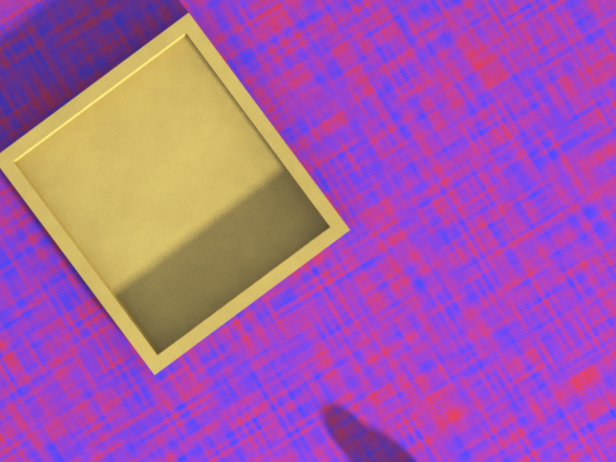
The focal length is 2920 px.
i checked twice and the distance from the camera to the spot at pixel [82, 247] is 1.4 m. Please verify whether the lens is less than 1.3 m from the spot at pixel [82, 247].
No

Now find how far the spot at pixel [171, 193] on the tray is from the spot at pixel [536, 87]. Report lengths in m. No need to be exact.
~0.2 m

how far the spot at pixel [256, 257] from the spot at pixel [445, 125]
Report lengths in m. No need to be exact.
~0.1 m

